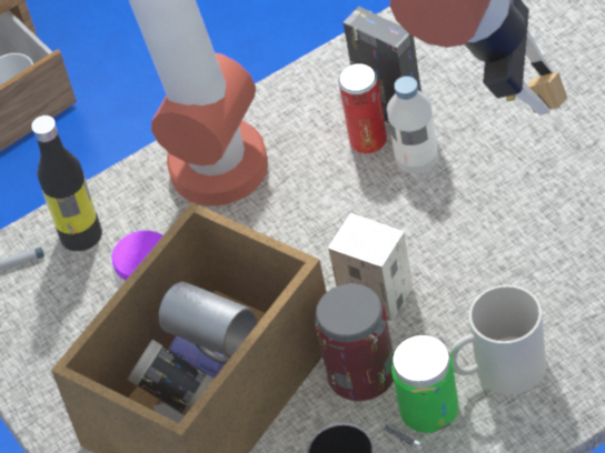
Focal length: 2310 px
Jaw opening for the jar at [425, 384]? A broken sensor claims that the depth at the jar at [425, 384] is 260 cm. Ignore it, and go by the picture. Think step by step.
Distance from the camera ≈ 285.3 cm
Endpoints: (395, 389), (454, 379)
Apparent size = √((454 - 395)² + (389 - 379)²) = 60 px
True size = distance from the camera · apparent size / focal length = 285.3 · 60 / 2310 = 7.4 cm
